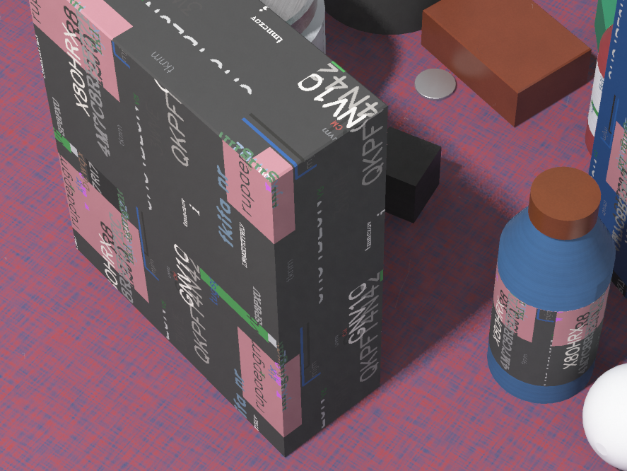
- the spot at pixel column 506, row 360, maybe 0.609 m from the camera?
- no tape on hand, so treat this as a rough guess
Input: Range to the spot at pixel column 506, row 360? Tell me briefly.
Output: Approximately 0.82 m.
